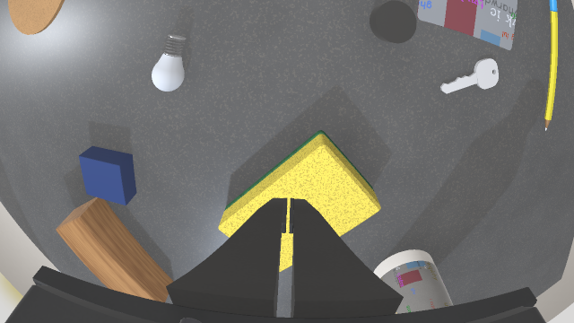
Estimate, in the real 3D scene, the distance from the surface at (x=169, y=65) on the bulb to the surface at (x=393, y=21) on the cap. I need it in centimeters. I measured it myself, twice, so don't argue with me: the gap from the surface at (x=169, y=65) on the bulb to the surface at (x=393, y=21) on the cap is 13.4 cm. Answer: 13.4
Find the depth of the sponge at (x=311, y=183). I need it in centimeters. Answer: 16.7
